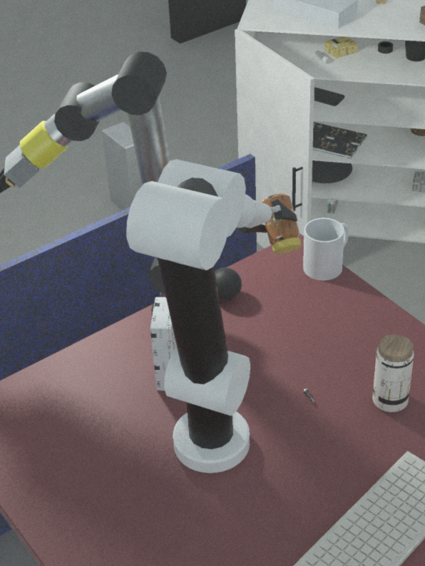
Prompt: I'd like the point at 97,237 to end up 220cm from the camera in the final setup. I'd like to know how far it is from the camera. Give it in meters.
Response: 2.31 meters

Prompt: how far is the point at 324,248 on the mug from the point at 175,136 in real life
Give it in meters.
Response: 1.91 meters

